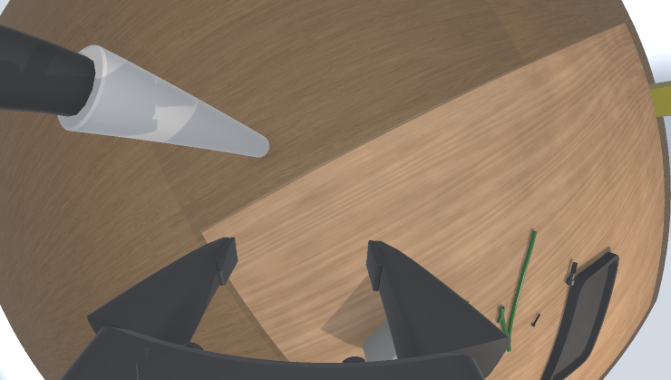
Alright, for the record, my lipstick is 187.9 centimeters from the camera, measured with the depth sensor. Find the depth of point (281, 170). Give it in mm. 992
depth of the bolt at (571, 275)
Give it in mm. 207
